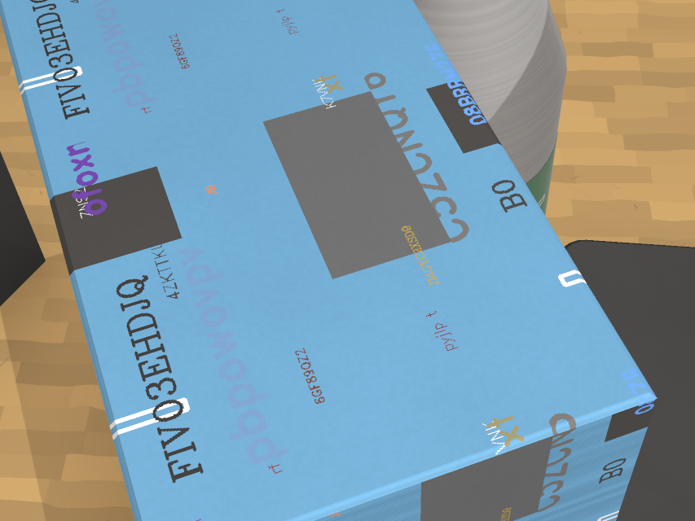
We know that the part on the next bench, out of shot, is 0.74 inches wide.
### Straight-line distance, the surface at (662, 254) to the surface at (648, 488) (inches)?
Roughly 4 inches.

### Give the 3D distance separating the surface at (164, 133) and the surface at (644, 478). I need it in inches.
Roughly 10 inches.

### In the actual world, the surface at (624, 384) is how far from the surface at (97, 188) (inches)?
Roughly 3 inches.

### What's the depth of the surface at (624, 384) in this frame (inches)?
Roughly 5 inches.

